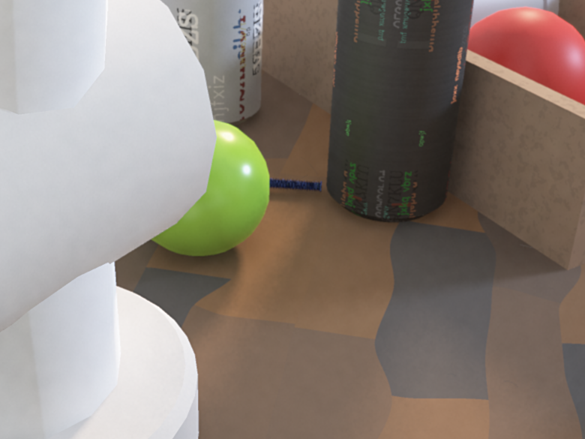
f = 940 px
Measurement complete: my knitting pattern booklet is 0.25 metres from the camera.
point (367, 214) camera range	0.469 metres.
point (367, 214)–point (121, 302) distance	0.161 metres.
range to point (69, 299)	0.271 metres.
